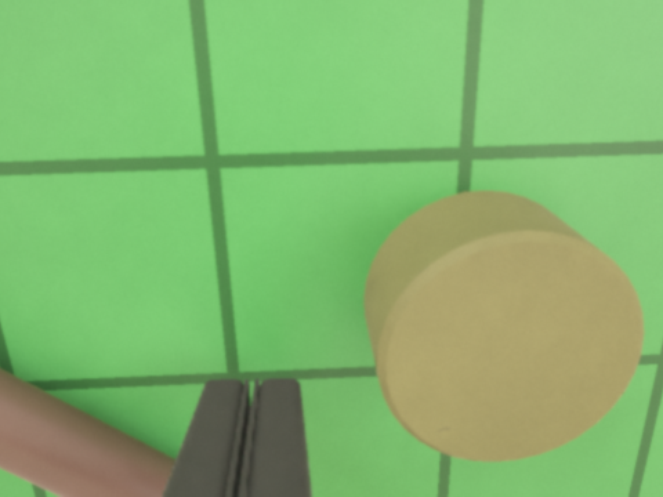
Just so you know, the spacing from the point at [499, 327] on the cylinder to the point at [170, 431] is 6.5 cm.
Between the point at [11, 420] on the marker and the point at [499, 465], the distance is 8.9 cm.
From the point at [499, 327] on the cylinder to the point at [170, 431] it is 6.5 cm.
